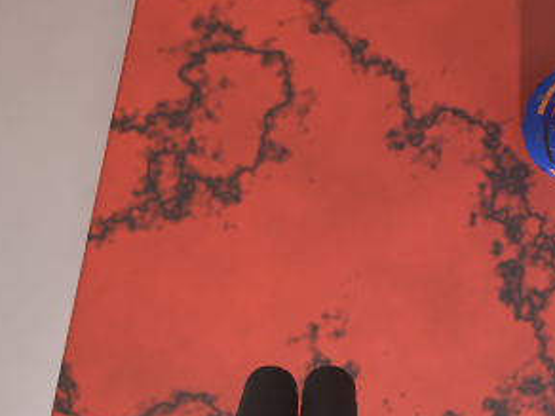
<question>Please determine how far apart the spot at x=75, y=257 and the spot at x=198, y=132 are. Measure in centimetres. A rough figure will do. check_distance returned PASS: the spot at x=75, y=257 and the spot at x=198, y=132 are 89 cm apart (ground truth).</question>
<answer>89 cm.</answer>
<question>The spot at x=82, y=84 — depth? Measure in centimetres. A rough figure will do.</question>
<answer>127 cm.</answer>
